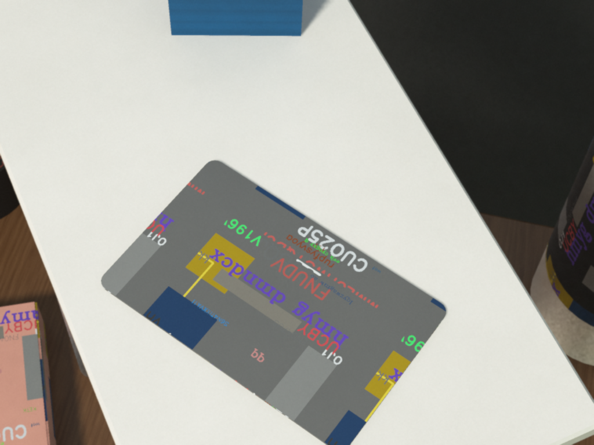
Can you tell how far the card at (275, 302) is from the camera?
0.342 meters

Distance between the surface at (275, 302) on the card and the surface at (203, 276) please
0.022 meters

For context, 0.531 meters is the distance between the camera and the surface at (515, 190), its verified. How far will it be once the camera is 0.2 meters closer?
0.331 meters

